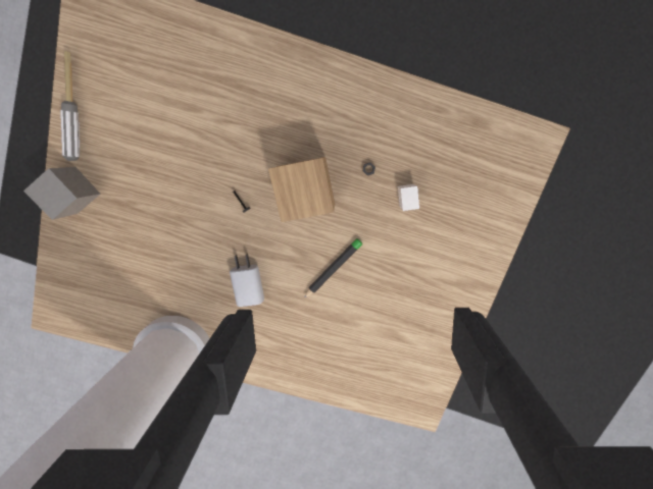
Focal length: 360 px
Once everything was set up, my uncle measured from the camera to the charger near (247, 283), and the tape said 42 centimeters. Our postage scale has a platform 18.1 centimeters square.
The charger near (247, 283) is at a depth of 42 centimeters.
